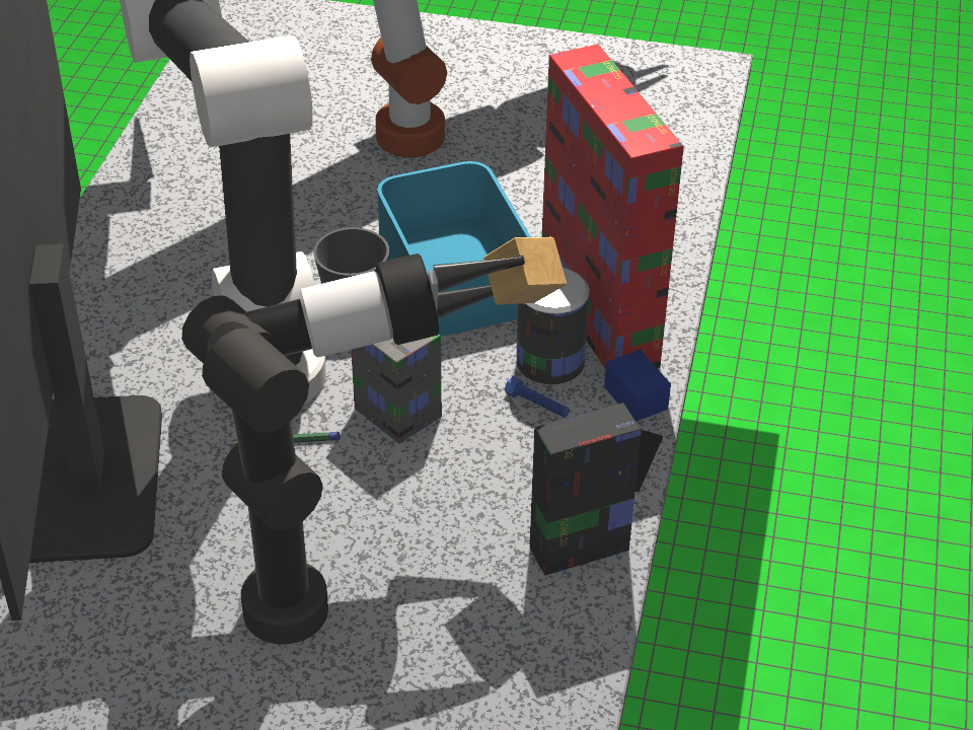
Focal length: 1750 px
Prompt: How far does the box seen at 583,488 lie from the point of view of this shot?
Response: 5.3 ft

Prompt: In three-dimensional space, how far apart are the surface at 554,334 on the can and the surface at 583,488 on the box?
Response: 0.8 ft

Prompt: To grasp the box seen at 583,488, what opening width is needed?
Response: 0.3 ft

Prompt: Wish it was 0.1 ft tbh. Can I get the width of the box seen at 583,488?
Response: 0.3 ft

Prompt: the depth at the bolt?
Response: 6 ft

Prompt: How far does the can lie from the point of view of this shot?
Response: 6 ft

